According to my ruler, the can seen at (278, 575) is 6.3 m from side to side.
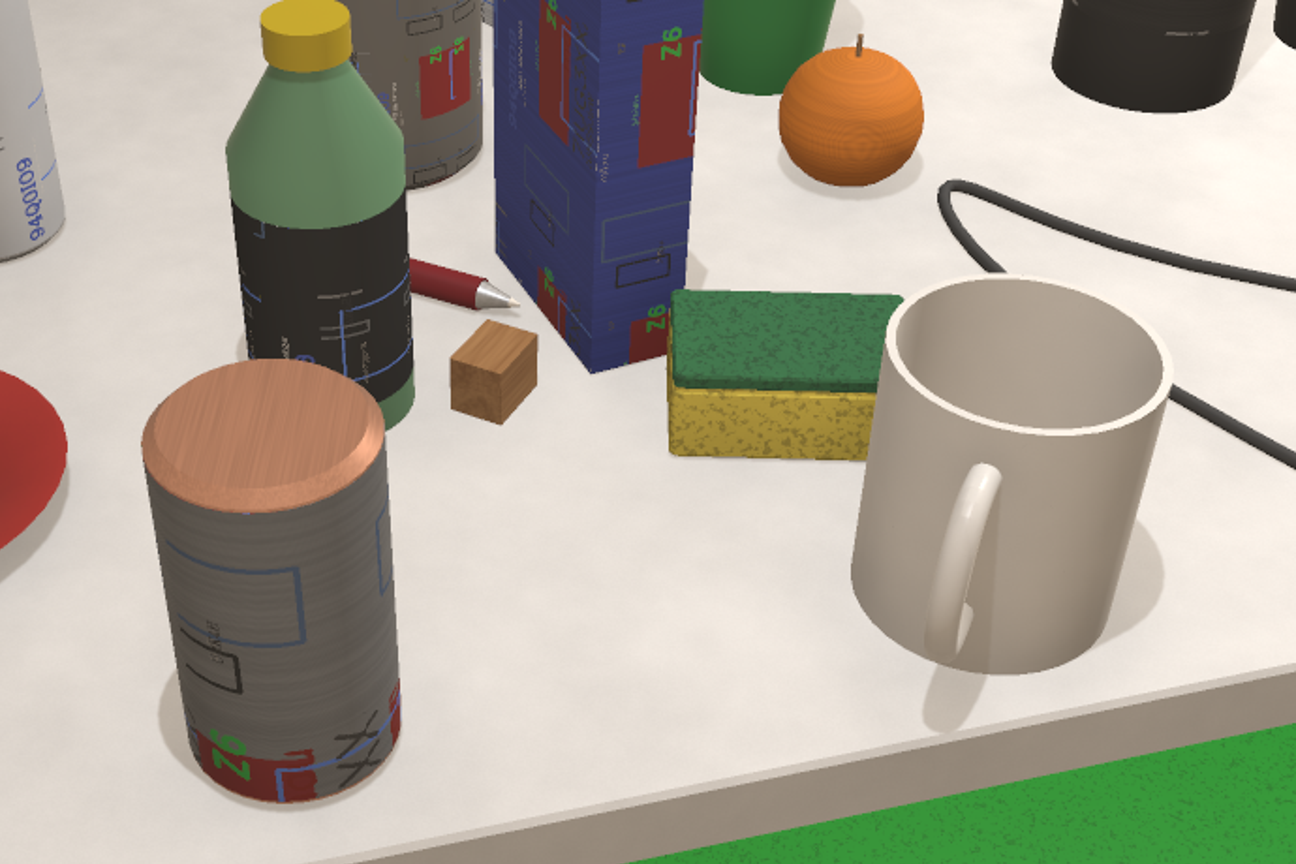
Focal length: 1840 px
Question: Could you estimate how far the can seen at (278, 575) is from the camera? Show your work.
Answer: 6.3 m can't be right, so I'll go by the picture.
Real size ≈ 6.3 cm
Edge pixels: (164, 590), (391, 571)
Size in pixels = √((391 − 164)² + (590 − 571)²) = 228 px
Distance = focal length × real size / size in pixels = 1840 × 6.3 / 228 = 50.8 cm
